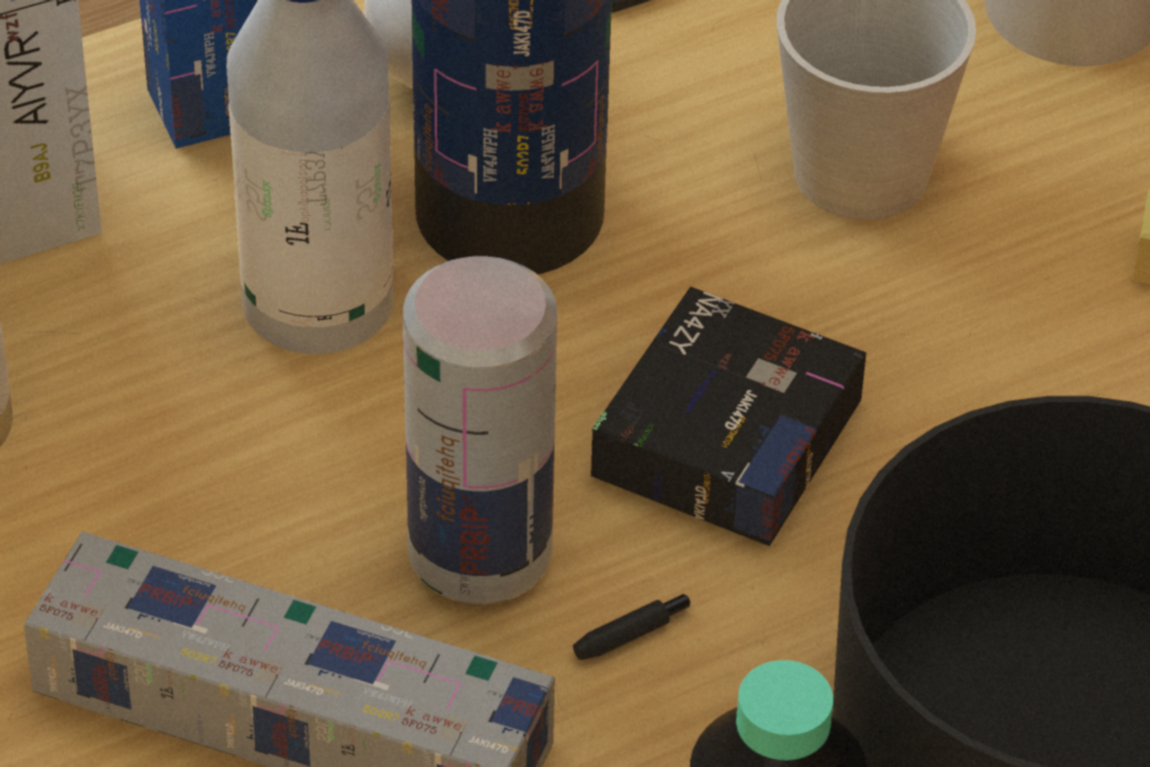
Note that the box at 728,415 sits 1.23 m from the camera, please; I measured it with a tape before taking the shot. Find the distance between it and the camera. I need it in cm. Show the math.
Depth: about 123.0 cm (as stated)
There's nothing to calculate: the depth is 123.0 cm.
